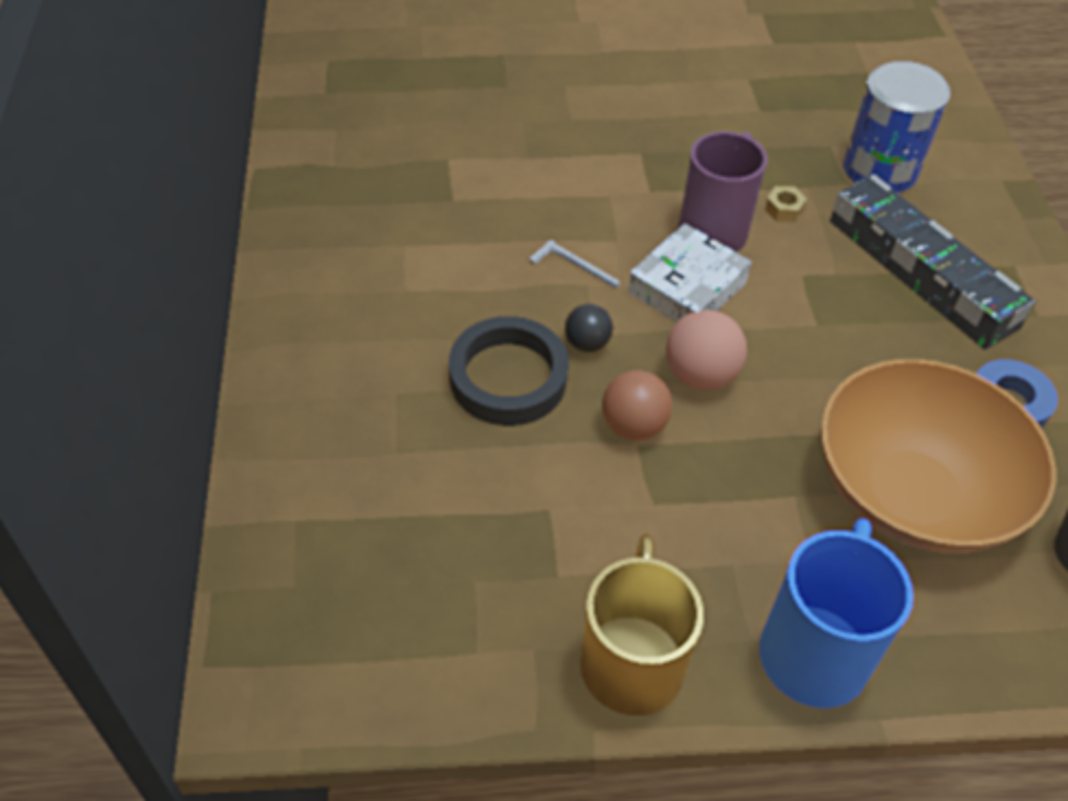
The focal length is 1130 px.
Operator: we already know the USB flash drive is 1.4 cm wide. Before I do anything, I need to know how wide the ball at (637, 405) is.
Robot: It's about 5.3 cm across.
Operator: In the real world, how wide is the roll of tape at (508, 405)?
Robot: I'd say 9.9 cm.
